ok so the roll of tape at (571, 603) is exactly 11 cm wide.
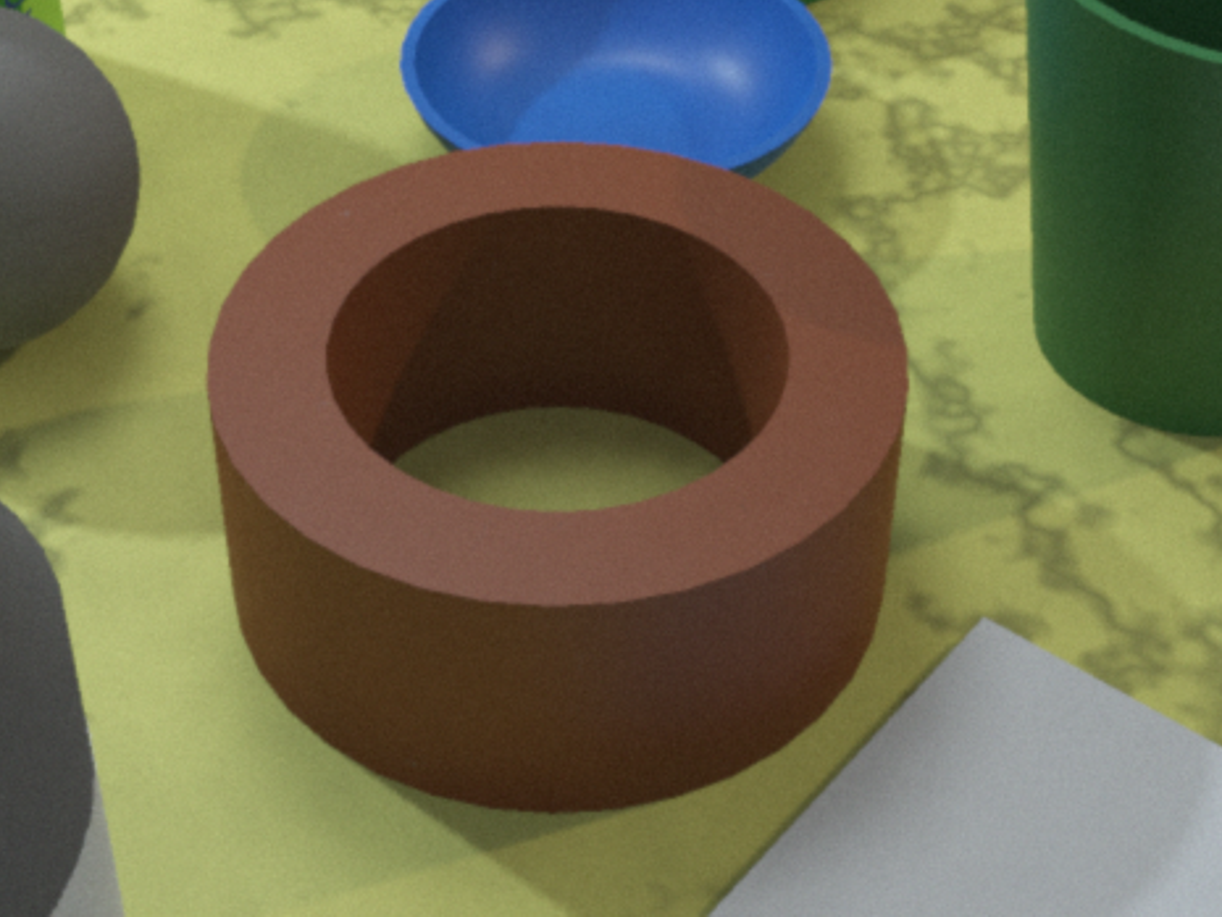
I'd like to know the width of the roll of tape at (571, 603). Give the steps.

Actual size: about 11.0 cm (given)
So the width is 11.0 cm.
